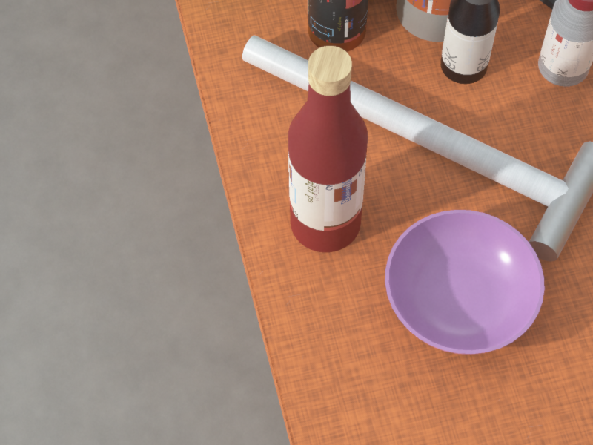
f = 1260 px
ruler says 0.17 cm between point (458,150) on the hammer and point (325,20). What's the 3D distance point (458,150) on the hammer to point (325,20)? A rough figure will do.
It looks closer to 0.17 m, so I'd double-check that 0.17 cm.
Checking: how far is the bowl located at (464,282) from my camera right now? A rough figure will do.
about 1.04 m
